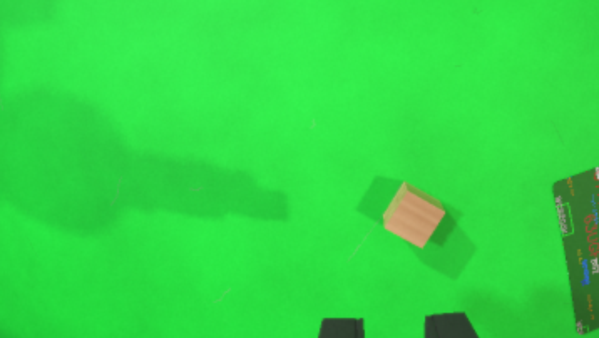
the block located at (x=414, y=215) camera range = 19.8 centimeters
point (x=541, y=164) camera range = 20.4 centimeters
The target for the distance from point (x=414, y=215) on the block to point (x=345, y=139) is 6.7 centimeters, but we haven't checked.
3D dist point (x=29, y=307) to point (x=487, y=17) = 28.7 centimeters
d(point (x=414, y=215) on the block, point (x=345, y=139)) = 4.4 centimeters
